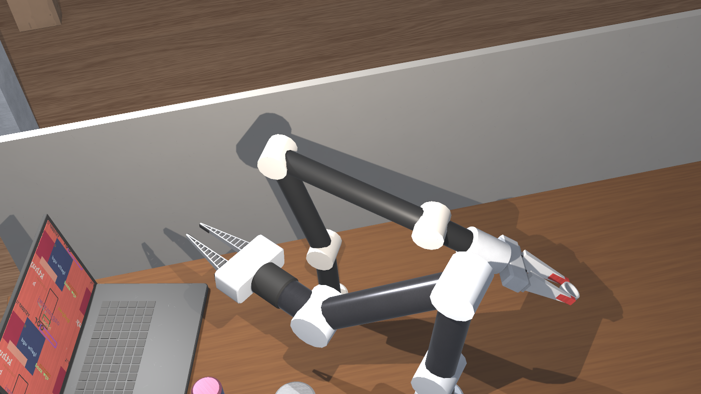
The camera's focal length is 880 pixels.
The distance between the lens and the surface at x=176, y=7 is 3.67 m.
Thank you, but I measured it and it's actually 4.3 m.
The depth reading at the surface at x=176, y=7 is 4.3 m.
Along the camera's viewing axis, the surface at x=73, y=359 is 2 m out.
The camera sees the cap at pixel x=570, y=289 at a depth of 1.81 m.
